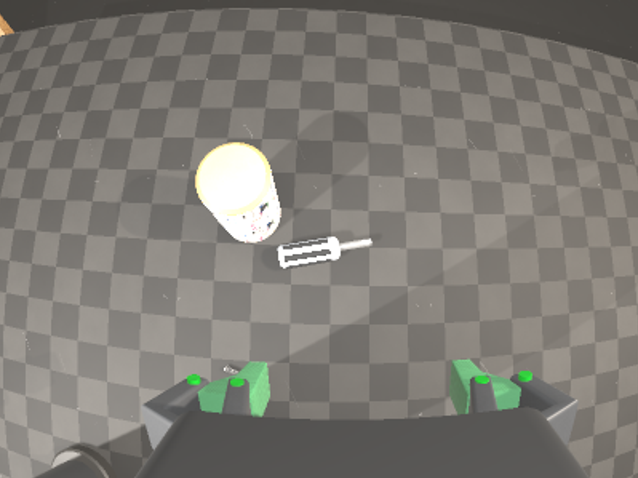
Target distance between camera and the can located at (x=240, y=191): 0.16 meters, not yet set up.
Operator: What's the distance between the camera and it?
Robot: 0.328 meters
